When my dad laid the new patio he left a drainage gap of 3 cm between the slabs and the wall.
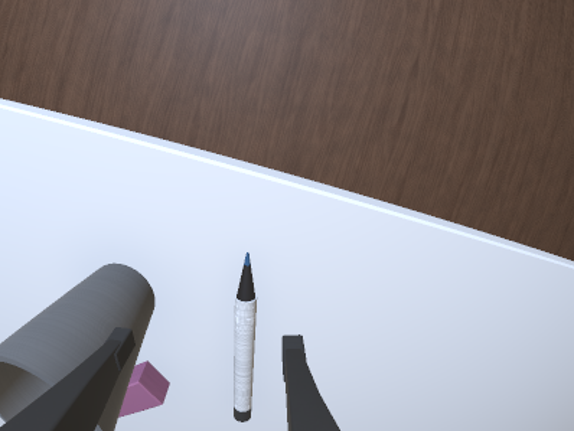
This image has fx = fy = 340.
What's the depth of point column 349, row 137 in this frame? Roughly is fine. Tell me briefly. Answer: Around 108 cm.
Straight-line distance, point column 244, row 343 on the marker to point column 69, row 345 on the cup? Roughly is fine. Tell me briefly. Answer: Straight line: 11 cm.
